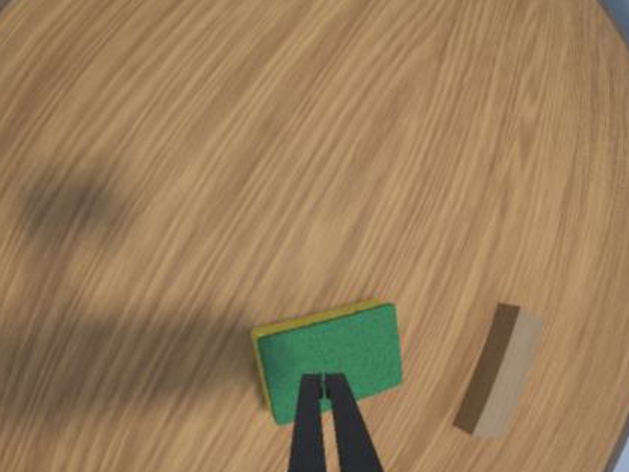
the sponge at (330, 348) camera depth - 23cm
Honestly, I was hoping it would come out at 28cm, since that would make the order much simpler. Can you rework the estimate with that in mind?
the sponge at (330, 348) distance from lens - 23cm
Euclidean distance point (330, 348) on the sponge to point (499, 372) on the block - 17.7cm
